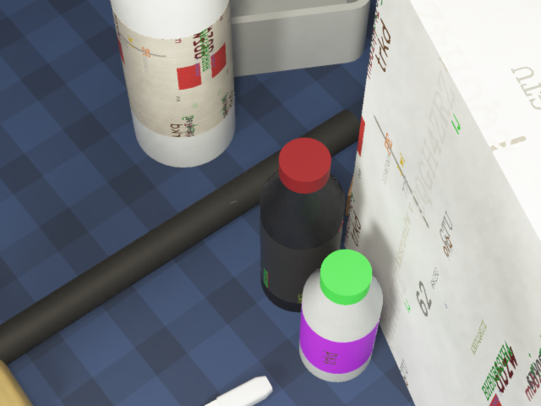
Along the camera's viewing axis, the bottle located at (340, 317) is 65 cm out.
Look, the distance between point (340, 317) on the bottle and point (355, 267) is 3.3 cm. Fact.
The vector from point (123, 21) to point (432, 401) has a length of 30.6 cm.
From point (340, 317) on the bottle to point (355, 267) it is 3.3 cm.
